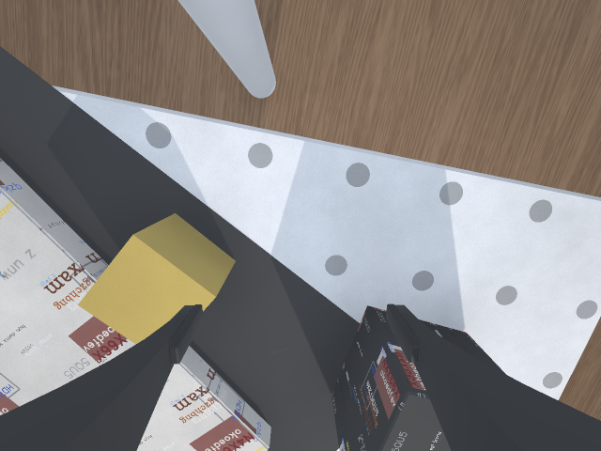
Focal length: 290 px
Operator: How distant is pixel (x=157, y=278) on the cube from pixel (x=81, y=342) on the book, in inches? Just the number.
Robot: 3.3
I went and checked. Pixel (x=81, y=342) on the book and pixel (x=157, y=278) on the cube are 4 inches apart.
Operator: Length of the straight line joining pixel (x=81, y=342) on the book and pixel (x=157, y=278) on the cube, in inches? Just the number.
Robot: 4
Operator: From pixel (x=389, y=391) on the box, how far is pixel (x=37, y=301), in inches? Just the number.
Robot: 8.8
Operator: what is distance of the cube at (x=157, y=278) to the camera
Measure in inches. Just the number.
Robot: 5.8
